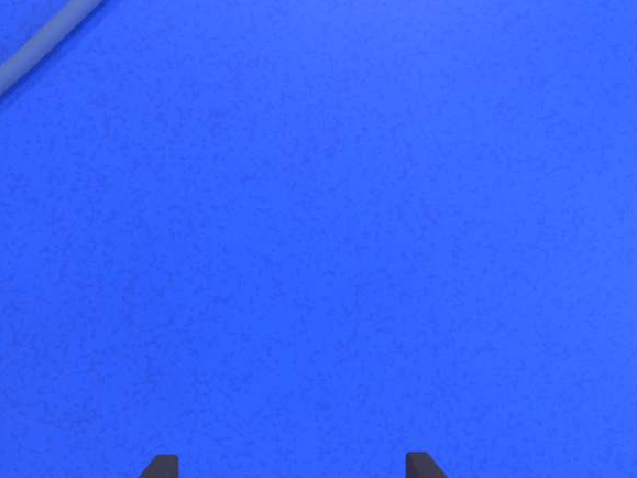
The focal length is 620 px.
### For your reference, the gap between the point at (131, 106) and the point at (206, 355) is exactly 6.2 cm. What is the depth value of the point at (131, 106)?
14.7 cm.

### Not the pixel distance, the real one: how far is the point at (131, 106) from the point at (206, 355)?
6.2 cm.

